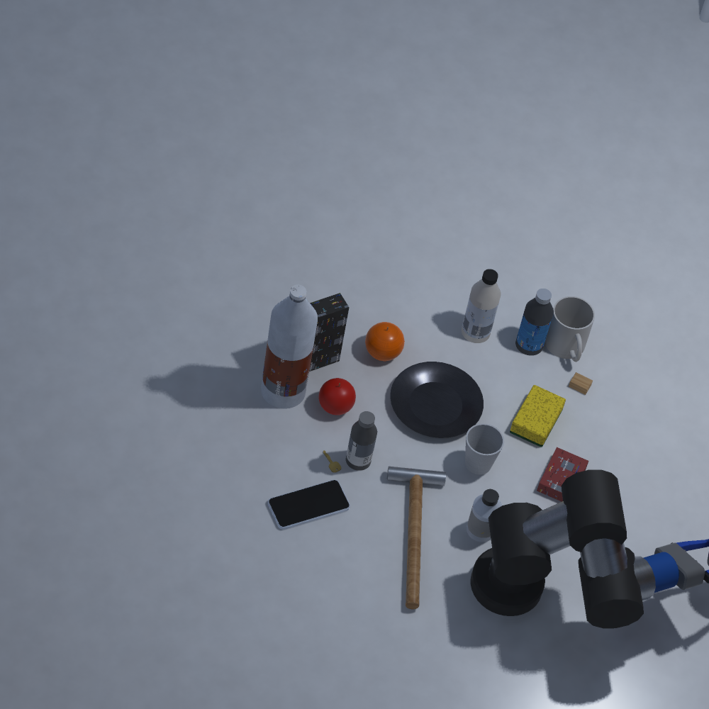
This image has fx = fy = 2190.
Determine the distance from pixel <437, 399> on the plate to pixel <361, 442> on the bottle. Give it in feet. The direct distance between pixel <437, 399> on the plate and pixel <361, 442> on the bottle works out to 0.8 feet.
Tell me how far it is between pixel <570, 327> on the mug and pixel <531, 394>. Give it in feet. Between pixel <570, 327> on the mug and pixel <531, 394>, the distance is 0.5 feet.
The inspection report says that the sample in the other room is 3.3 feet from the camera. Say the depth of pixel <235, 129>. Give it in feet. The z-distance from the camera to pixel <235, 129> is 15.4 feet.
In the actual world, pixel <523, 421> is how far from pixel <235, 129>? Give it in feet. From pixel <523, 421> to pixel <235, 129> it is 3.1 feet.
